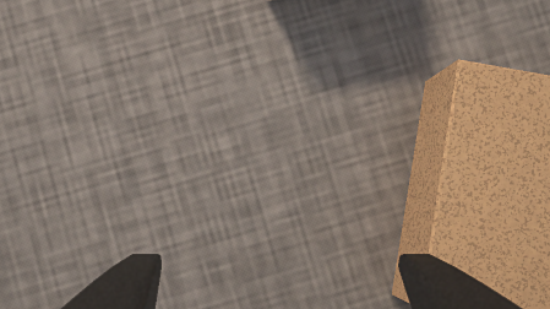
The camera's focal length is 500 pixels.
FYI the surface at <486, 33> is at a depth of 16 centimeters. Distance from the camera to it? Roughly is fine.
16 centimeters.
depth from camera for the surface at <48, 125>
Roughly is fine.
Approximately 15 centimeters.
